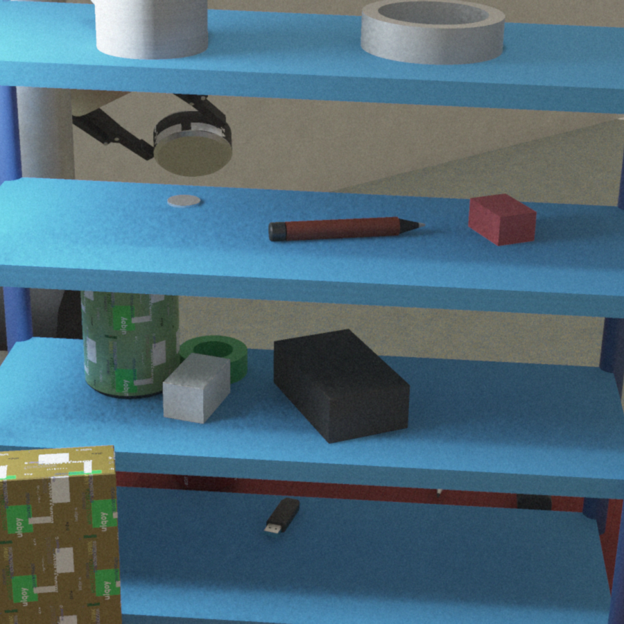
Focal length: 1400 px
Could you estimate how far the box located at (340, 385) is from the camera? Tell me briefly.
Maybe 102.7cm.

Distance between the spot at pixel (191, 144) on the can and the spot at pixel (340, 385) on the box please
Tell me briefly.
approx 55.4cm

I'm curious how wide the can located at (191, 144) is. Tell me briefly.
Something like 8.4cm.

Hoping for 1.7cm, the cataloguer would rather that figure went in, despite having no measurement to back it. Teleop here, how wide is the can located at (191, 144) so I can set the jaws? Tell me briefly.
Approximately 8.4cm.

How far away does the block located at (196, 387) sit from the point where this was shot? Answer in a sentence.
I'd estimate 103.3cm.

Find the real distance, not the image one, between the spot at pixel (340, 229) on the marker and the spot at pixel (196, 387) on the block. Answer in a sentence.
I'd say 15.9cm.

